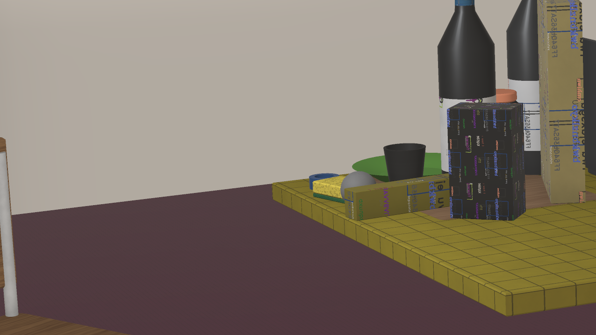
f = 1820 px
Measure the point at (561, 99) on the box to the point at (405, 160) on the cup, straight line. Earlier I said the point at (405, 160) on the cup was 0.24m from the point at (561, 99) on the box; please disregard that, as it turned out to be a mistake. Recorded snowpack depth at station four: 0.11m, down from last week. 0.27m.
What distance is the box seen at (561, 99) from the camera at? 2.7m.
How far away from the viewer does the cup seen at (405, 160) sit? 2.81m.
